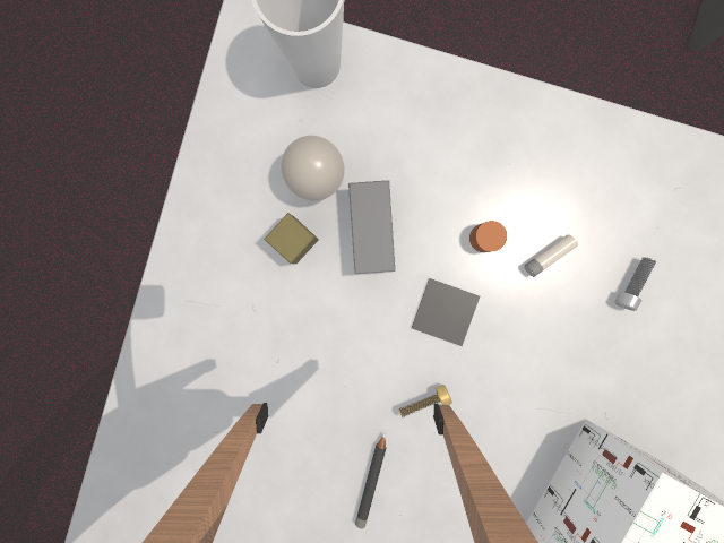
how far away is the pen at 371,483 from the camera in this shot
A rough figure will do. Roughly 35 centimeters
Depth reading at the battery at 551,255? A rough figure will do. Roughly 34 centimeters
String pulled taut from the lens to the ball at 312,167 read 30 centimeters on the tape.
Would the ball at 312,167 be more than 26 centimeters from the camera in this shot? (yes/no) Yes
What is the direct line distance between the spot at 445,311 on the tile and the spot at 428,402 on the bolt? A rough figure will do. Roughly 9 centimeters
